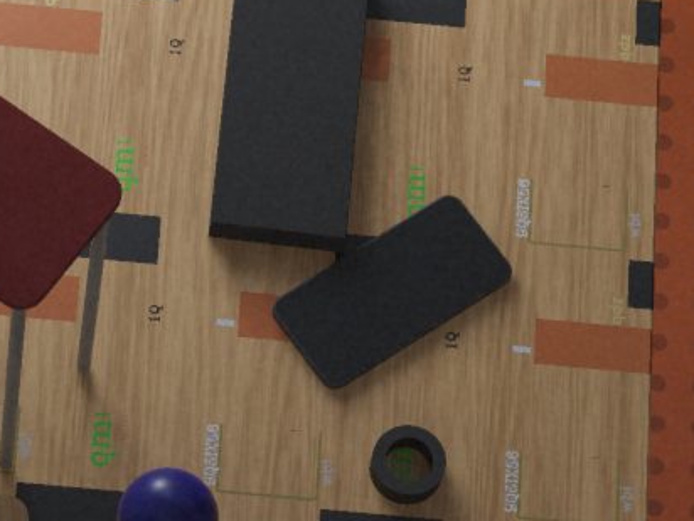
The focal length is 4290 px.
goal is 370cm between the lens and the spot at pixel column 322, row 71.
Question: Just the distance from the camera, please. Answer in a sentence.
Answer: The camera is separated from the spot at pixel column 322, row 71 by 296cm.

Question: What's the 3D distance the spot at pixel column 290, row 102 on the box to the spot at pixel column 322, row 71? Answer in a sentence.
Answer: Measured point to point, the spot at pixel column 290, row 102 on the box and the spot at pixel column 322, row 71 are 3cm apart.

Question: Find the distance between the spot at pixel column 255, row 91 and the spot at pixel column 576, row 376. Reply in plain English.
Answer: Straight-line distance, the spot at pixel column 255, row 91 to the spot at pixel column 576, row 376: 29cm.

